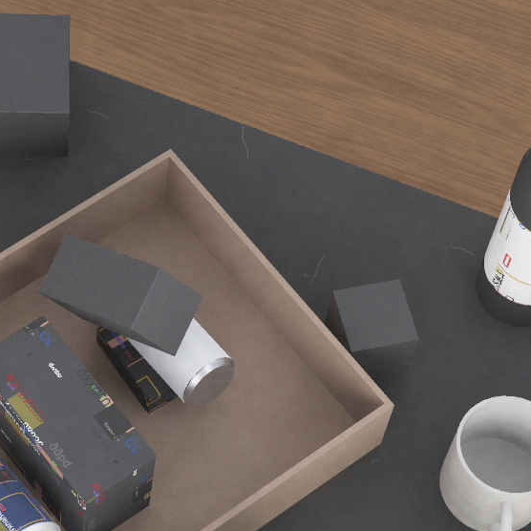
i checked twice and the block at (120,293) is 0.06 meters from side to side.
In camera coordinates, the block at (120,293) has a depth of 1.68 meters.
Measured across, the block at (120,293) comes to 0.06 meters.
